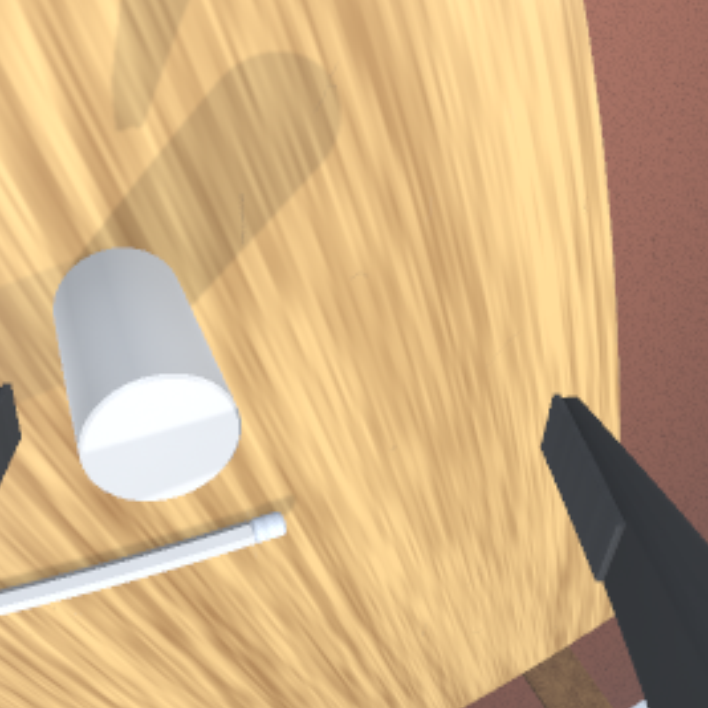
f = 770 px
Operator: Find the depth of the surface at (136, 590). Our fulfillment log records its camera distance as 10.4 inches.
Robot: 10.4 inches
